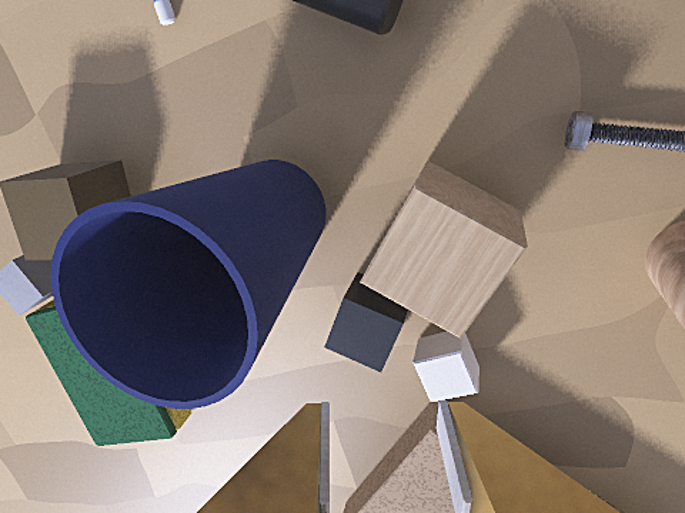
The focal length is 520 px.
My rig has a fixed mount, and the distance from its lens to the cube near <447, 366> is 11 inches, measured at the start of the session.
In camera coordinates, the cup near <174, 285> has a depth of 10 inches.
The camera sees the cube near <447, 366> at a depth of 11 inches.
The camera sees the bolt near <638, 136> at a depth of 9 inches.
